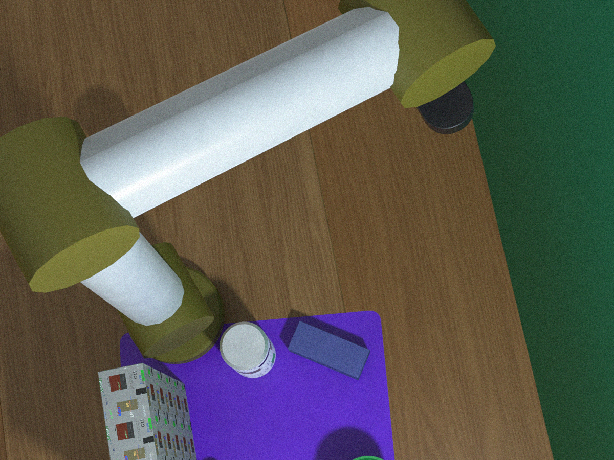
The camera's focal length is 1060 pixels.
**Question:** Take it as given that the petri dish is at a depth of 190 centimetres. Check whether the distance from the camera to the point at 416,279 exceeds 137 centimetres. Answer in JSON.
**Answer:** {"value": true}

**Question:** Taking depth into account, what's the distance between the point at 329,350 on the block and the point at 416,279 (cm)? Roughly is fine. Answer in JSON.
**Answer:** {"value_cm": 79}

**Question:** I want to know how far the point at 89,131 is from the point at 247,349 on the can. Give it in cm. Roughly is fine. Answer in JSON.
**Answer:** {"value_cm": 46}

